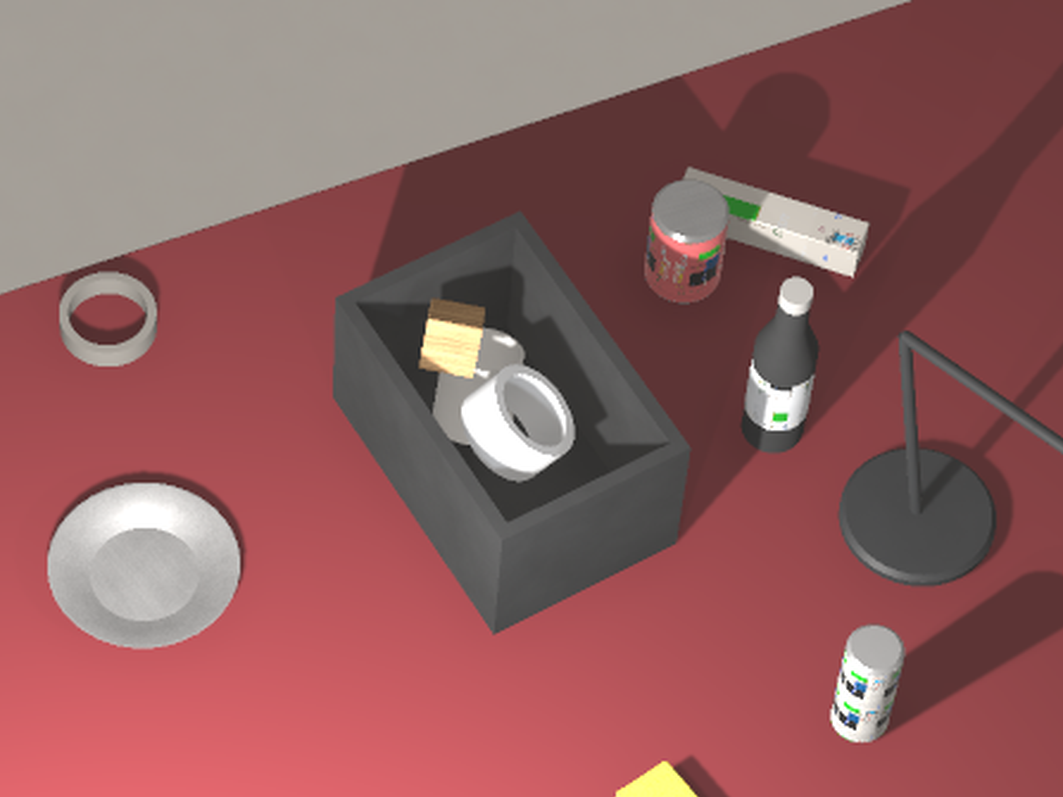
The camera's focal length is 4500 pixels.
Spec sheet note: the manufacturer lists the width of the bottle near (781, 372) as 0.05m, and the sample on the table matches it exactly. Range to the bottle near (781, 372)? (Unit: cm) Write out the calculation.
Actual size ≈ 5.0 cm (given)
Endpoints: (751, 360), (815, 371)
Size in pixels = √((815 - 751)² + (371 - 360)²) = 65 px
Distance from the camera = focal length · actual size / size in pixels = 4500 · 5.0 / 65 = 346.2 cm
